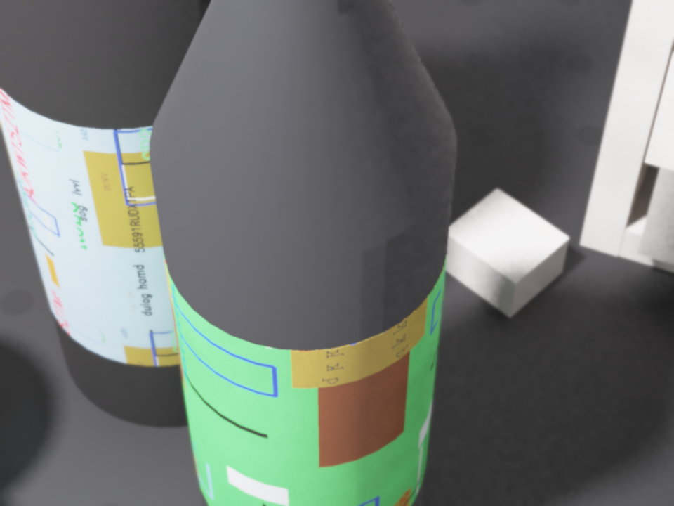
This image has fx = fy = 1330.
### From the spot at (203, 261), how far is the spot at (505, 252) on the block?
Around 22.5 cm, point to point.

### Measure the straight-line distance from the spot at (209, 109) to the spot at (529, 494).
Just about 23.5 cm.

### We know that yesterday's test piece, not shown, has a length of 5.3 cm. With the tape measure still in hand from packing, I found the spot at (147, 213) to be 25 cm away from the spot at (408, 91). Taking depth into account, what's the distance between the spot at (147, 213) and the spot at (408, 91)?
It's 25 cm, as stated.

